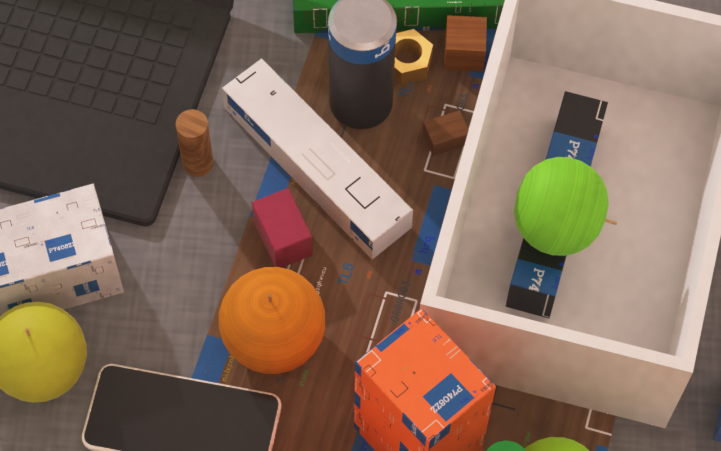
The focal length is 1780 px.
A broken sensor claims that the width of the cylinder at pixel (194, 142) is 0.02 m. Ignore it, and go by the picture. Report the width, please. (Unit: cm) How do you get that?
Depth ≈ 141.6 cm
Endpoints: (179, 145), (210, 140)
Size in the image = √((210 − 179)² + (145 − 140)²) = 31 px
Real size = depth × size in the image ÷ focal length = 141.6 × 31 ÷ 1780 = 2.5 cm
